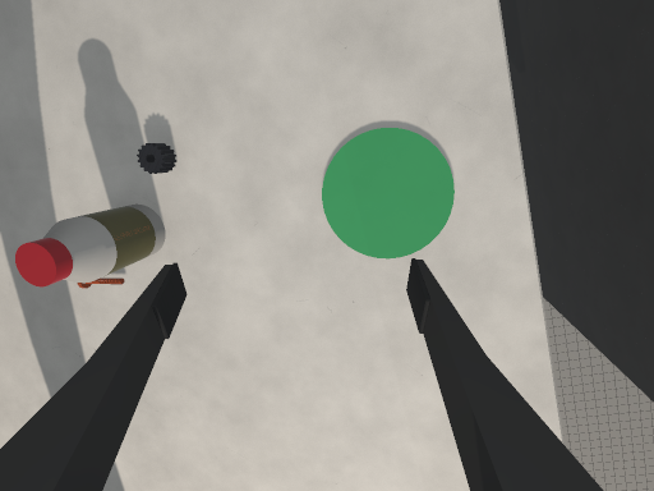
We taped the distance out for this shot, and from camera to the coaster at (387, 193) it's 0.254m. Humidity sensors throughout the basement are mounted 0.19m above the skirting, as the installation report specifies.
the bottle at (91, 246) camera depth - 0.225m.
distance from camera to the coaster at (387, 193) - 0.254m.
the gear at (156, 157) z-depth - 0.261m.
